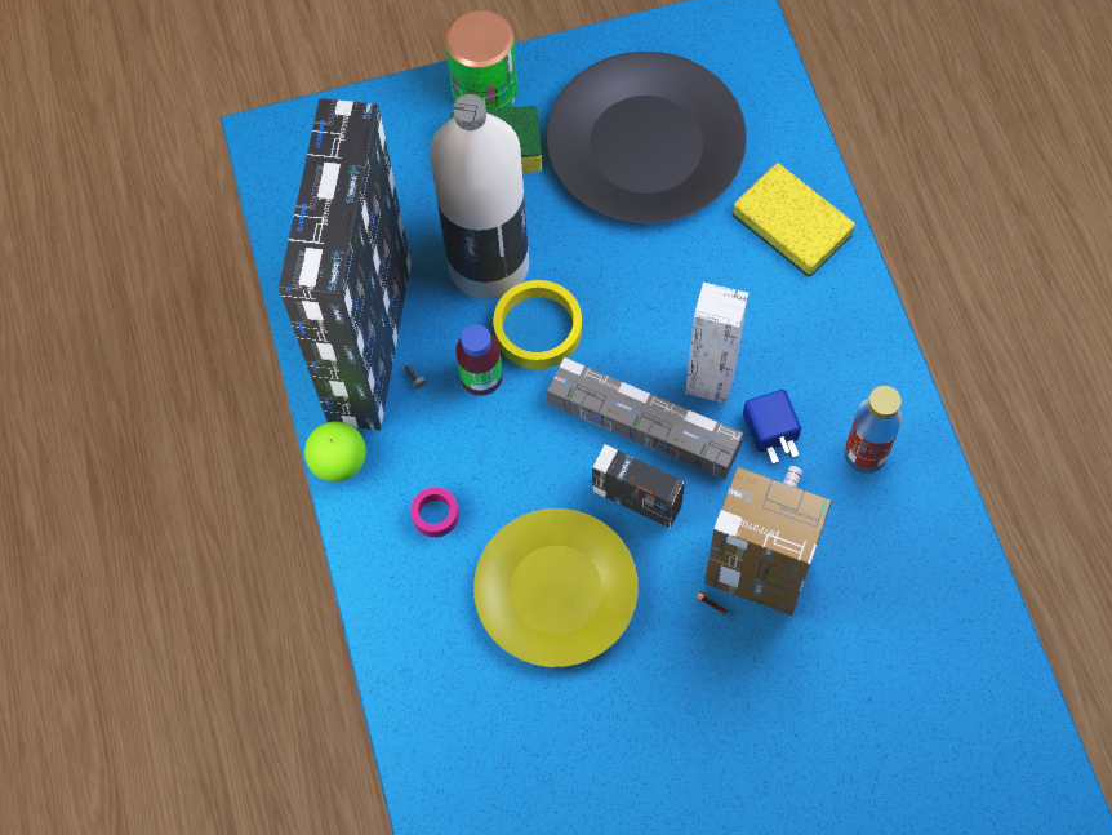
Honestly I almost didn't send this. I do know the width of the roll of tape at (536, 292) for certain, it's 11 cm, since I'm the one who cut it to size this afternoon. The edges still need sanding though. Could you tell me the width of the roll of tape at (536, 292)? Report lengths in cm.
11
